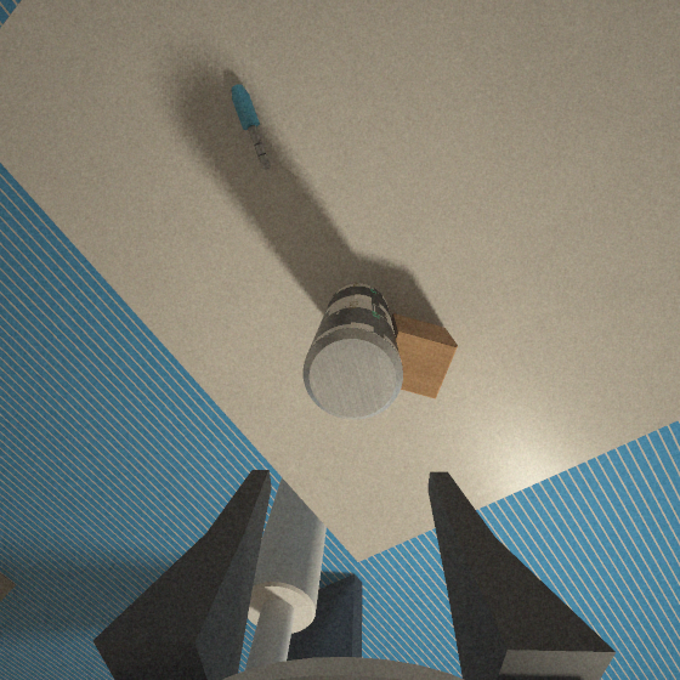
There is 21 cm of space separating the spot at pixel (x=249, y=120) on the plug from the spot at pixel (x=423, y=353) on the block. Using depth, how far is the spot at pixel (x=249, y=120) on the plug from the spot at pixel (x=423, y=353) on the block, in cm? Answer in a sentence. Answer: The segment joining the spot at pixel (x=249, y=120) on the plug and the spot at pixel (x=423, y=353) on the block has a length of 21 cm.
